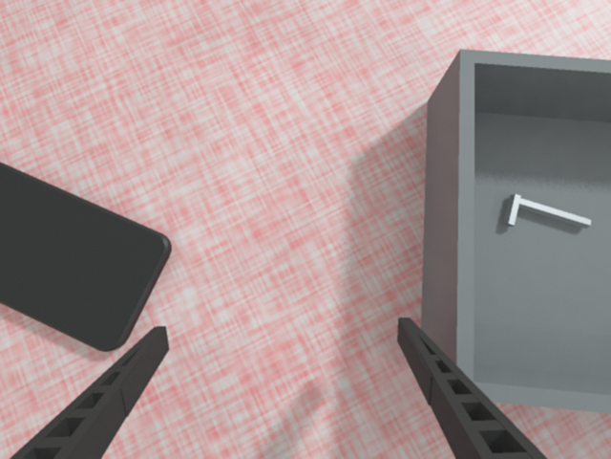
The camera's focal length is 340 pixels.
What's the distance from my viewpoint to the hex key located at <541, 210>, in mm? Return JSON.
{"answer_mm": 192}

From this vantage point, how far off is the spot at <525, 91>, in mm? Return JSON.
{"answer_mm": 184}

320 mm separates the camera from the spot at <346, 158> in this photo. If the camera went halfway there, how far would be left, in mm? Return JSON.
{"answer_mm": 160}

